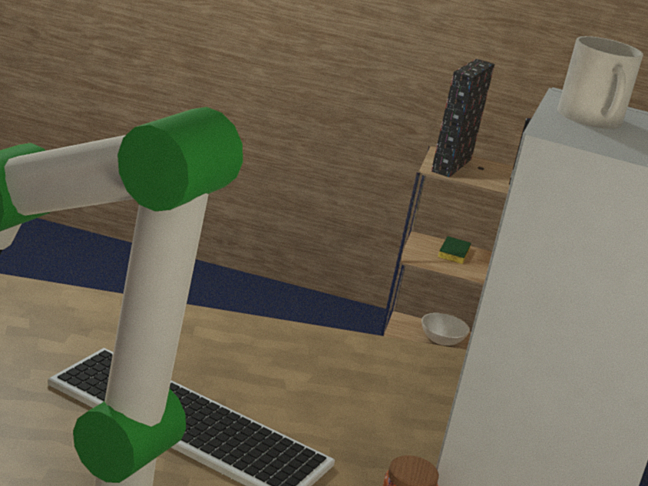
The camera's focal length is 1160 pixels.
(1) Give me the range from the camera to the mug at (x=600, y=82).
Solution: 1.42 metres.
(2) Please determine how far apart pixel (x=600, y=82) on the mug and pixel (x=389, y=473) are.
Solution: 0.57 metres.
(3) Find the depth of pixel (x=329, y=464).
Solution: 1.69 metres.
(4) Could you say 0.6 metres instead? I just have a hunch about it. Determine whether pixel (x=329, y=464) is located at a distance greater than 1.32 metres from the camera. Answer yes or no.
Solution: Yes.
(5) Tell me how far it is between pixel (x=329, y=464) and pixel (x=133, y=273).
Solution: 0.54 metres.
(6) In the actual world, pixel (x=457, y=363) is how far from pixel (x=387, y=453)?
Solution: 0.34 metres.
